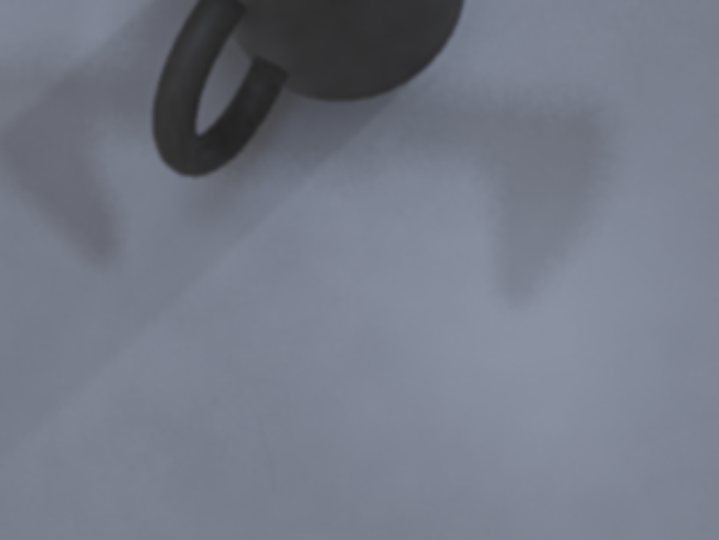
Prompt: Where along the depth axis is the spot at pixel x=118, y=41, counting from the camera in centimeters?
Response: 33.3

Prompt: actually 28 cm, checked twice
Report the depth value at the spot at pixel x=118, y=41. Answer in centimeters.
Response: 28

